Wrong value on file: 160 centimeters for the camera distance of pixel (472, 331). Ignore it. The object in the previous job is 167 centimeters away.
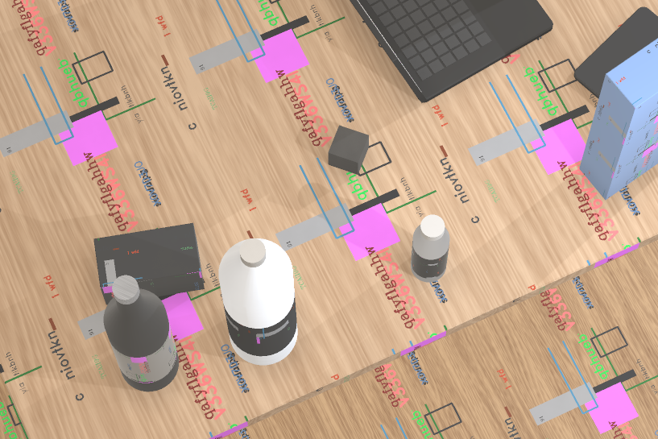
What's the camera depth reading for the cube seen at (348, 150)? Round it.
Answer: 267 centimeters
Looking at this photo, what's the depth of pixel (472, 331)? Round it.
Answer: 331 centimeters
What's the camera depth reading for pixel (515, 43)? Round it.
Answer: 275 centimeters
